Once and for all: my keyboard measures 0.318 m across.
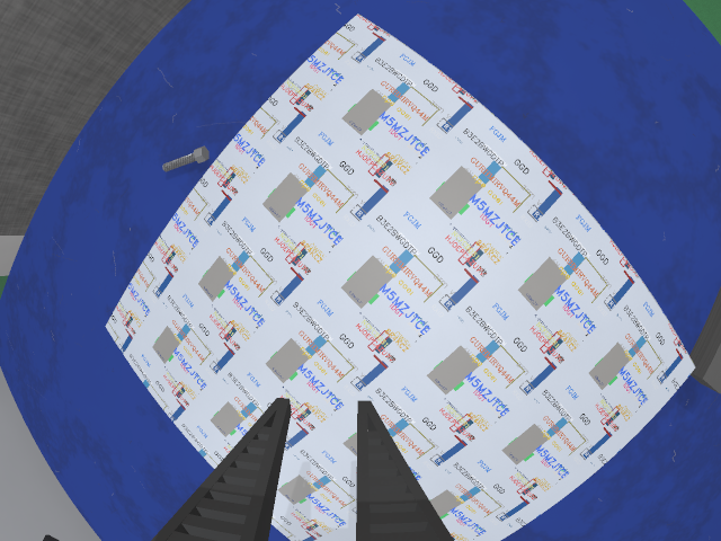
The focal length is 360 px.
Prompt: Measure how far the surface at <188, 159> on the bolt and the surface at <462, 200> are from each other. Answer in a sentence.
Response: Measured in 3D, the distance from the surface at <188, 159> on the bolt to the surface at <462, 200> is 0.172 m.

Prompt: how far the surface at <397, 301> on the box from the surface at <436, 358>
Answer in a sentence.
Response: A straight line from the surface at <397, 301> on the box to the surface at <436, 358> would be 0.031 m long.

